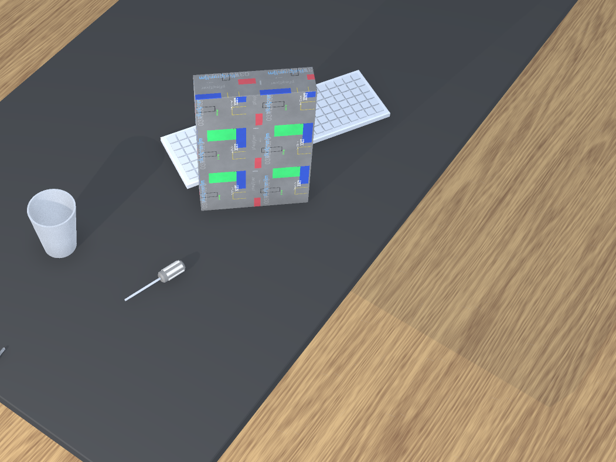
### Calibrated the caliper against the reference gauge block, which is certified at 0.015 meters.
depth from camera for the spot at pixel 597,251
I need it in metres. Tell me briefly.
Approximately 2.79 meters.

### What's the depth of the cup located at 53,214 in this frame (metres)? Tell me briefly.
It's 1.84 meters away.

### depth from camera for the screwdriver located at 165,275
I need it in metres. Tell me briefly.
That's 1.81 meters.

